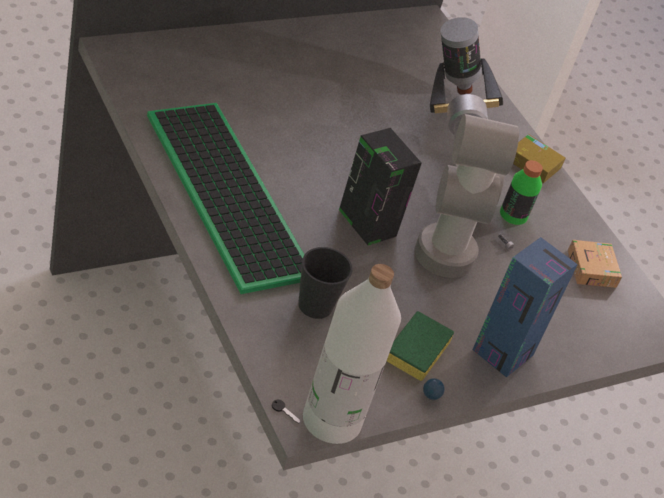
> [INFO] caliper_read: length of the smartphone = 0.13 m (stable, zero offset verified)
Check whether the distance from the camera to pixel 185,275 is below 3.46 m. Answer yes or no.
yes
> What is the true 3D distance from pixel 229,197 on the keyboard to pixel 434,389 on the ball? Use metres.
That's roughly 0.49 m.
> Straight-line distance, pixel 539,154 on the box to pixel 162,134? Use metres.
roughly 0.69 m
